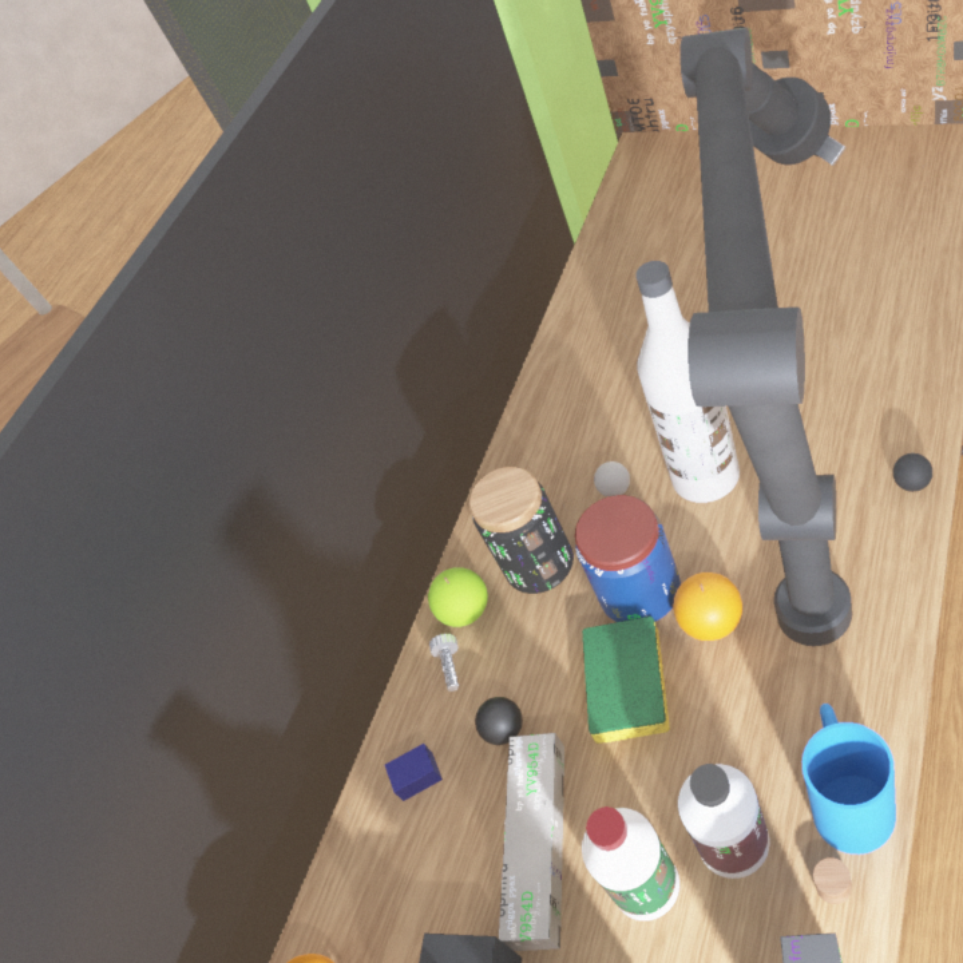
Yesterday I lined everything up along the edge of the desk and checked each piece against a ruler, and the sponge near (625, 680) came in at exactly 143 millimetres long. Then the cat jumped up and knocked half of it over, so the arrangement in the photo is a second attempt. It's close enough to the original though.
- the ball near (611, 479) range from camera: 1396 millimetres
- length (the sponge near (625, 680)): 143 millimetres
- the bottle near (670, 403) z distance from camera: 1235 millimetres
